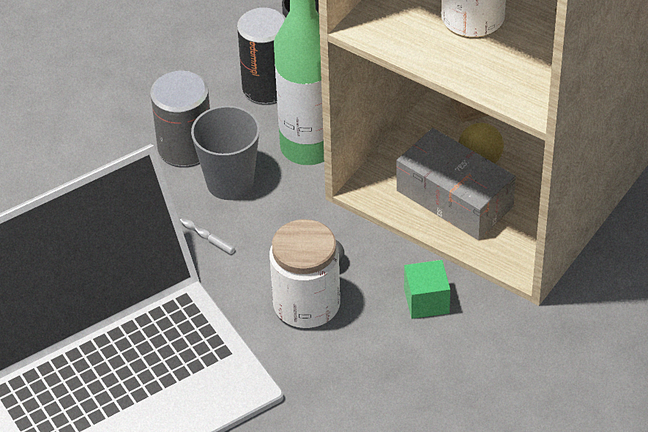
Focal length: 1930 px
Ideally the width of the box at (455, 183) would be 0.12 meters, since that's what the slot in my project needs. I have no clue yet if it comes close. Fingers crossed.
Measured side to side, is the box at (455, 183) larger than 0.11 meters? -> no
